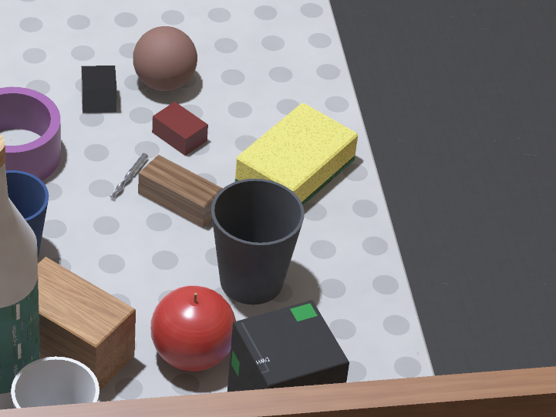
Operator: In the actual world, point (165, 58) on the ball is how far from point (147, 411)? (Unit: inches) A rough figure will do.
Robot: 35
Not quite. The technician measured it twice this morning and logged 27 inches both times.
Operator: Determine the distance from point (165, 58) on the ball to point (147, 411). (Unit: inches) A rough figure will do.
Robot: 27
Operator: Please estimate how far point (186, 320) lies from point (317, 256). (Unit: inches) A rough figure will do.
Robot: 6
